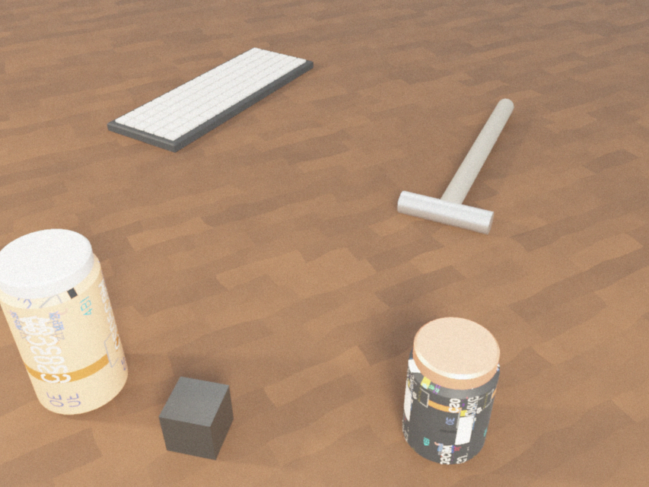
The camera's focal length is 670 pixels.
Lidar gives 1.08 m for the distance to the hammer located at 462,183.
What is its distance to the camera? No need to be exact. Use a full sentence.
The distance between the lens and the hammer located at 462,183 is 1.08 m.
